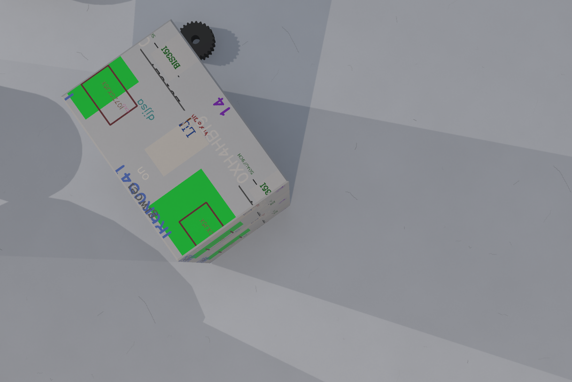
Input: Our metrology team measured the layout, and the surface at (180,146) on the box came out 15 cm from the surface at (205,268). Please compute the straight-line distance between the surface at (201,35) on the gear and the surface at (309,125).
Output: About 7.7 cm.
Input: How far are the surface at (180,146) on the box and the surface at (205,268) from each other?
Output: 15 cm.
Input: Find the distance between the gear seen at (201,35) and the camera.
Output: About 50.6 cm.
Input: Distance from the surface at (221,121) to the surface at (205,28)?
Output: About 15.3 cm.
